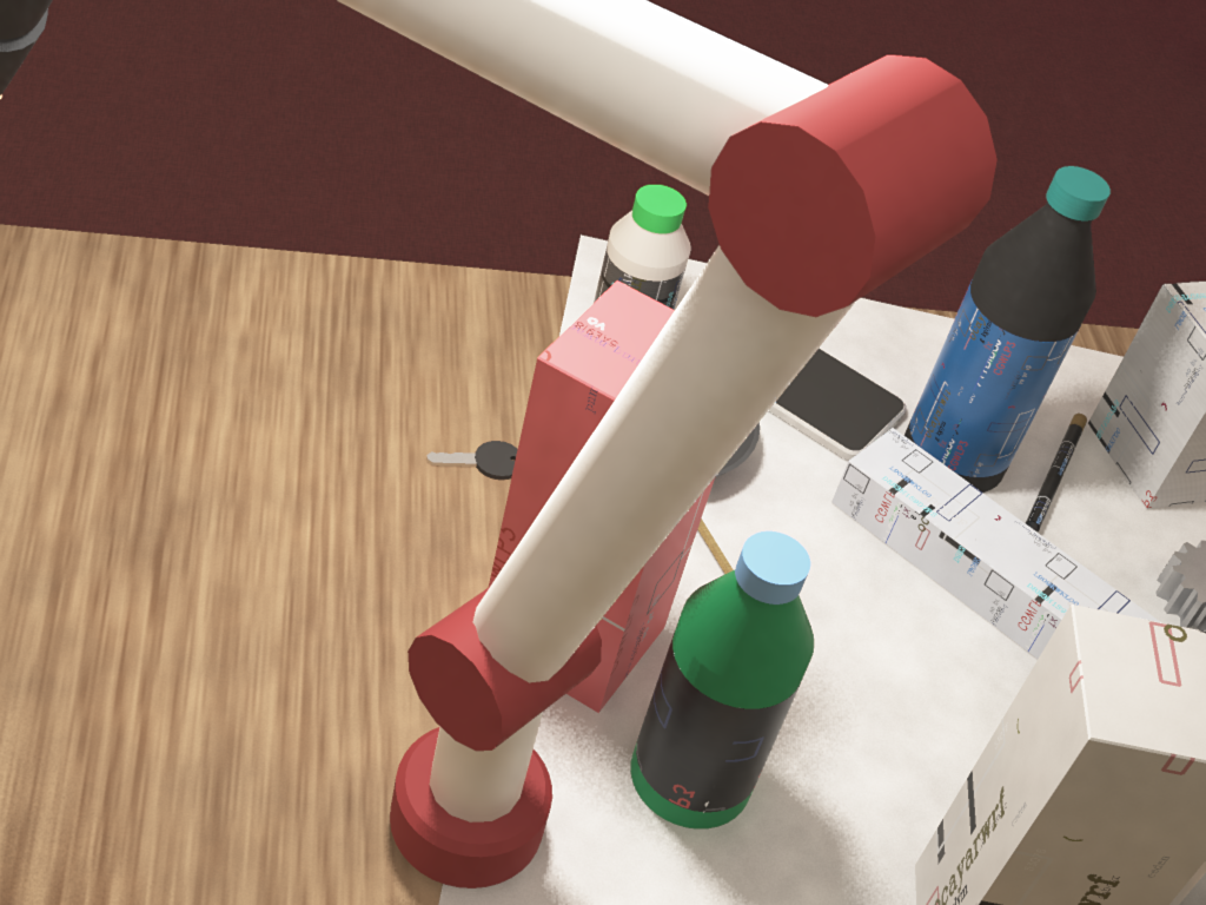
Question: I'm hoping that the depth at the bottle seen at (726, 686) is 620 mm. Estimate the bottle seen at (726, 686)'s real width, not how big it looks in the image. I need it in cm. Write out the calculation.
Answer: Depth ≈ 75.1 cm
Opposite edges: (667, 654), (790, 703)
Size in pixels = √((790 - 667)² + (703 - 654)²) = 132 px
Focal length ≈ 1680 px
True size = depth × size in pixels / focal length = 75.1 × 132 / 1680 = 5.9 cm
